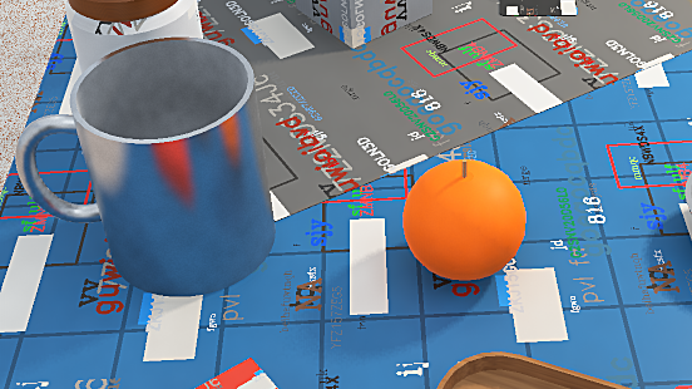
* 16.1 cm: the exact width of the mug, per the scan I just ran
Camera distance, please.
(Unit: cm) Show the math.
Actual size ≈ 16.1 cm (your figure)
Opposite edges: (25, 188), (264, 154)
Size in the image = √((264 - 25)² + (188 - 154)²) = 241 px
Focal length ≈ 1120 px
Depth = focal length · actual size / size in the image = 1120 · 16.1 / 241 = 74.8 cm
